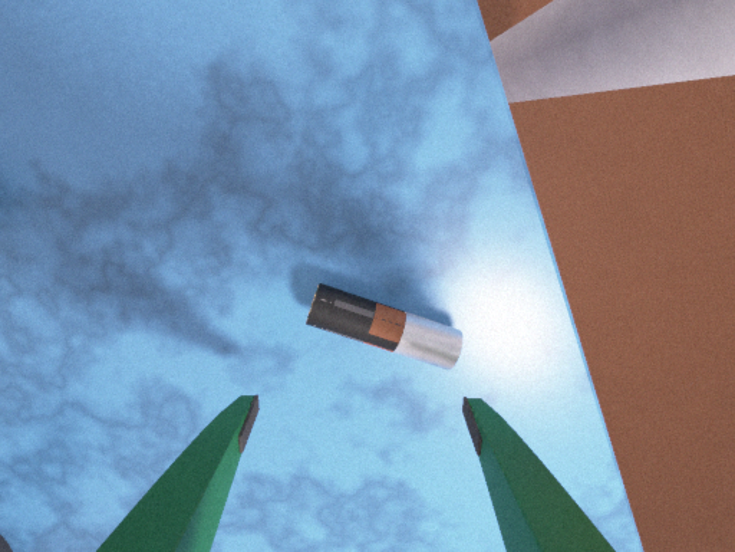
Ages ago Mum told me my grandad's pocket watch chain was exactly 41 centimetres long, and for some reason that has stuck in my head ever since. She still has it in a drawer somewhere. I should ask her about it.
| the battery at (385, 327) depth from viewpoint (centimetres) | 17.3 |
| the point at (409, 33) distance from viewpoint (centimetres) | 15.2 |
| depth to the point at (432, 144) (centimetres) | 16.5 |
